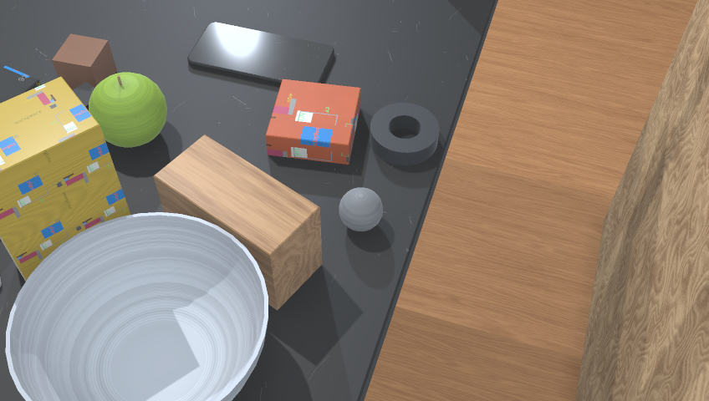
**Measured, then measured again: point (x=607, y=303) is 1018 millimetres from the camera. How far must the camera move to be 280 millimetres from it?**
738 millimetres

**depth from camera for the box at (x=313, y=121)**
About 564 millimetres

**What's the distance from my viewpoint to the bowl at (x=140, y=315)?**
About 483 millimetres

